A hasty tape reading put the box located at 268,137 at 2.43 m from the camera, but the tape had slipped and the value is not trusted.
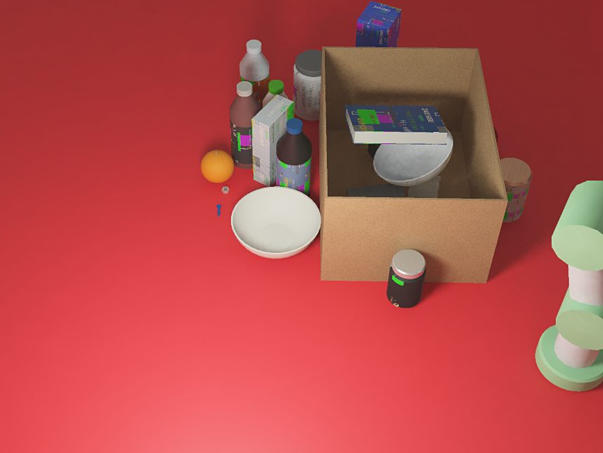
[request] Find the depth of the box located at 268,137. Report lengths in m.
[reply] Roughly 1.77 m.
